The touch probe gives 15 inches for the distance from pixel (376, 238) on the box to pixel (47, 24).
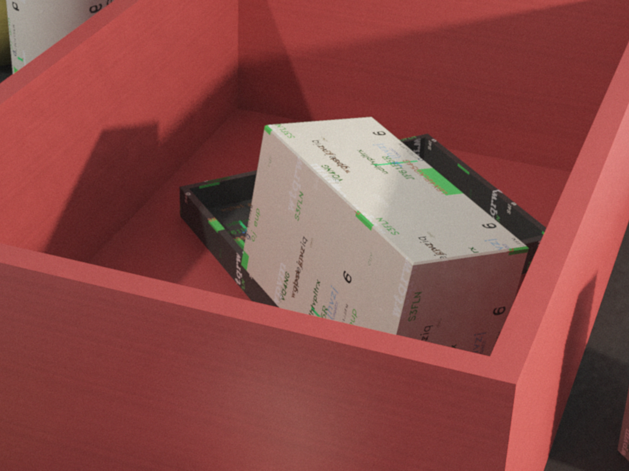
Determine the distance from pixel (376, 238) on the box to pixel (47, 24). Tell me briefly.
15 inches
